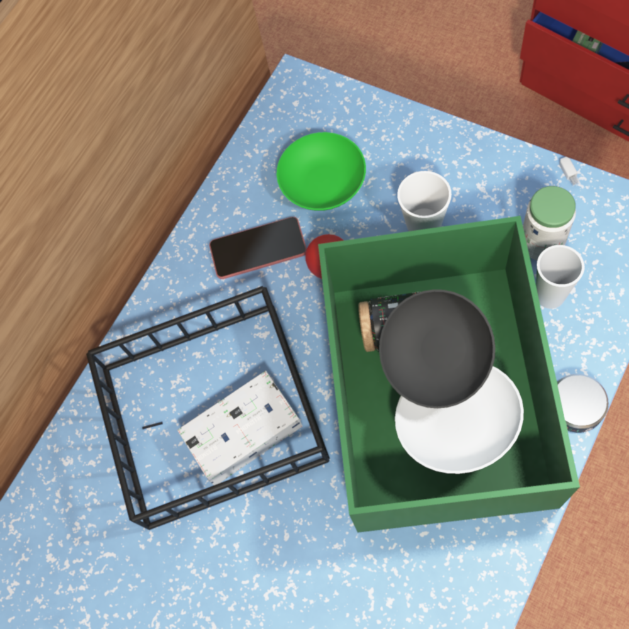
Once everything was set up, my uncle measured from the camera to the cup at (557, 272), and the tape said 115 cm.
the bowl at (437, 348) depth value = 105 cm.
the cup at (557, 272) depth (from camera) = 115 cm.
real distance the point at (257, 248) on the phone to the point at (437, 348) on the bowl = 33 cm.
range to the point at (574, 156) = 209 cm.
